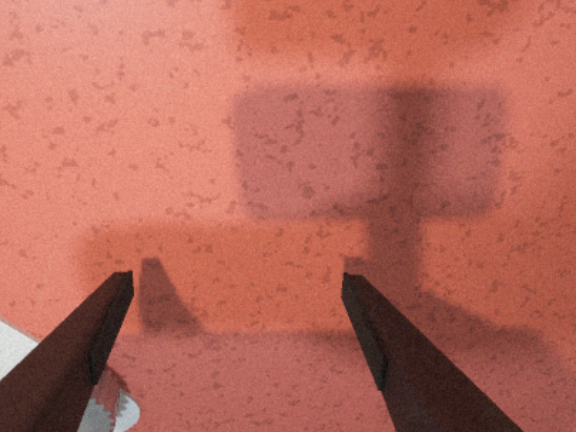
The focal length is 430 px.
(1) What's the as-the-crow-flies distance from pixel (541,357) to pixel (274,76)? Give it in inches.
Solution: around 8.3 inches
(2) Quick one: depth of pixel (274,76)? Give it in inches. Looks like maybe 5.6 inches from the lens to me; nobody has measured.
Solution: around 5.4 inches
